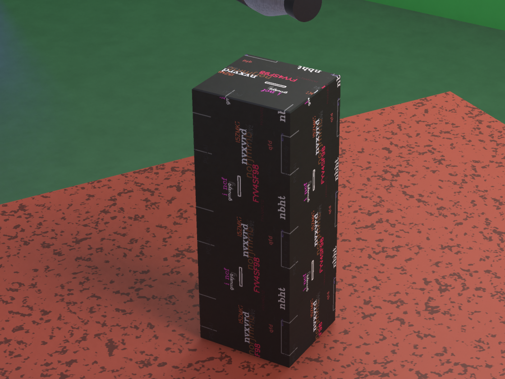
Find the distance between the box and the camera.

87.1 centimeters.

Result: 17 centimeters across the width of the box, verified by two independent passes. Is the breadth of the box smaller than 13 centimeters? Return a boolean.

False

